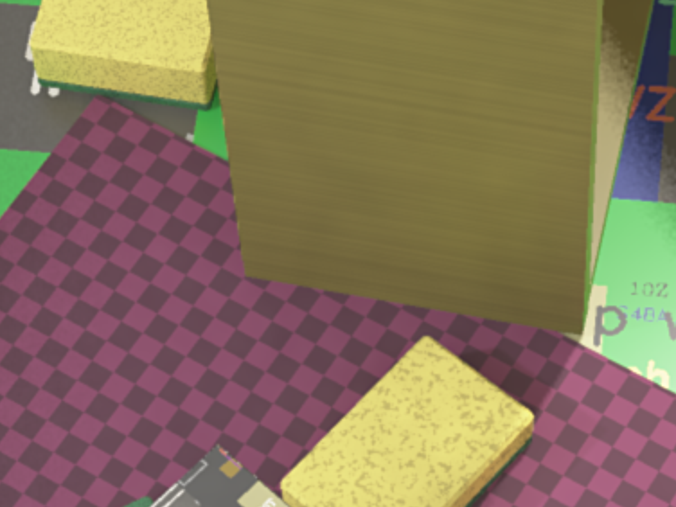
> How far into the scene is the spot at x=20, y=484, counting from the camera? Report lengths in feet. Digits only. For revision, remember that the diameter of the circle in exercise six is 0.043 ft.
5
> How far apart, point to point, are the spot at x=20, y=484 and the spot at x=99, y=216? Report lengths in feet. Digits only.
0.5
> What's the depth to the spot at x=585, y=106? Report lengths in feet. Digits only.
4.5
